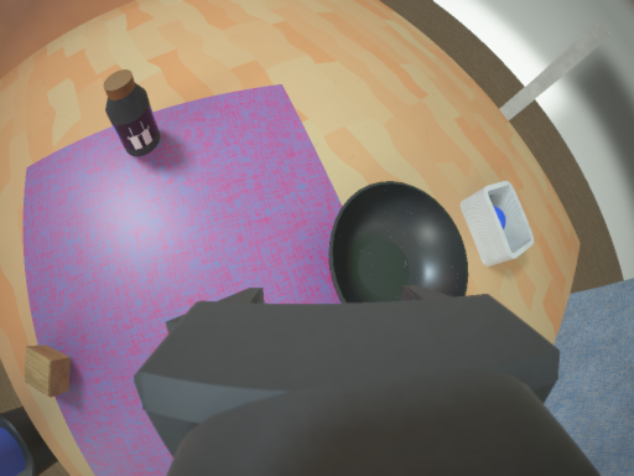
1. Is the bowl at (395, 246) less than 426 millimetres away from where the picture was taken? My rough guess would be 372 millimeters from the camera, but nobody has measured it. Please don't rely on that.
yes
